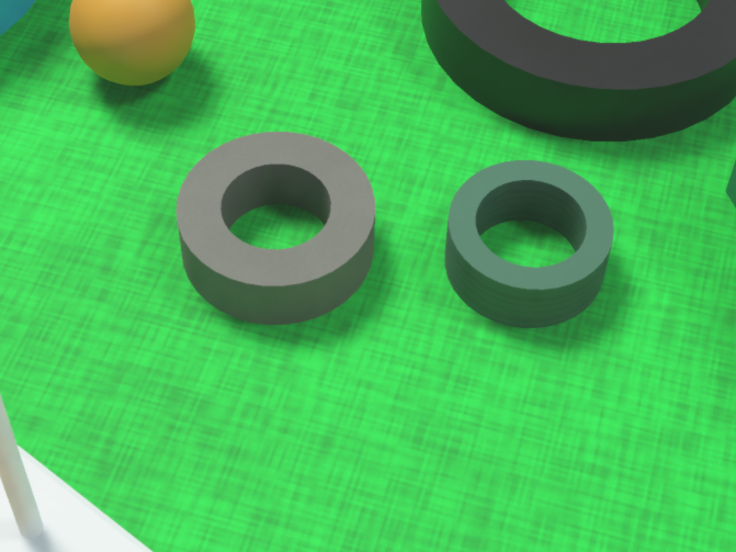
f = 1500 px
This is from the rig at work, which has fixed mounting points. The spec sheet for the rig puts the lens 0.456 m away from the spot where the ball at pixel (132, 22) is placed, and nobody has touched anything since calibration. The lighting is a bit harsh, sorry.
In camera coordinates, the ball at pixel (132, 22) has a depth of 0.456 m.
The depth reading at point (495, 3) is 0.478 m.
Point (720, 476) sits 0.405 m from the camera.
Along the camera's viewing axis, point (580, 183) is 0.44 m out.
